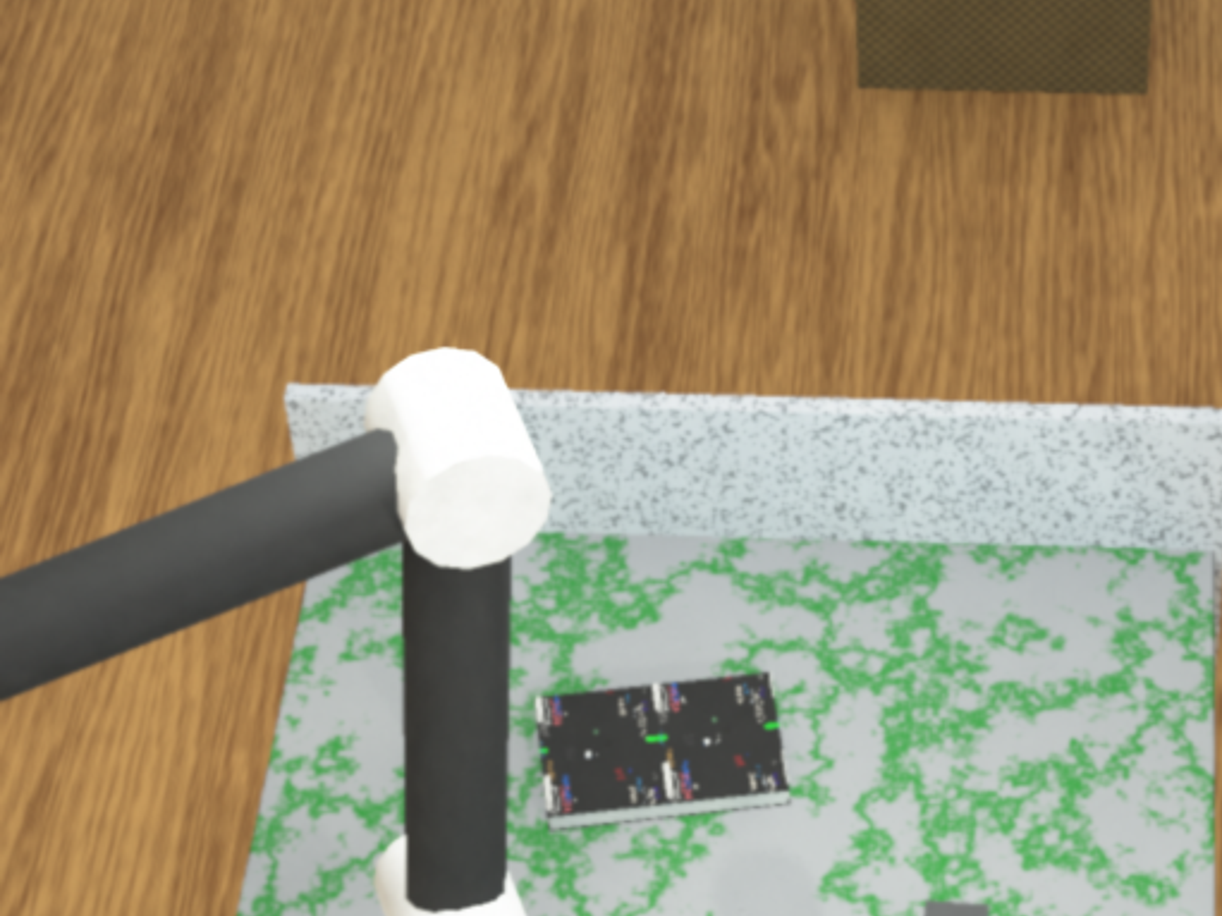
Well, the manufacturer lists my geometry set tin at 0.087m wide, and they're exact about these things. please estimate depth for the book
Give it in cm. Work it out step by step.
True size ≈ 21.6 cm
Edges: (541, 764), (781, 737)
Apparent size = sqrt((781 - 541)^2 + (764 - 737)^2) = 242 px
Focal length ≈ 3810 px
Distance = focal length * true size / apparent size = 3810 * 21.6 / 242 = 340.1 cm
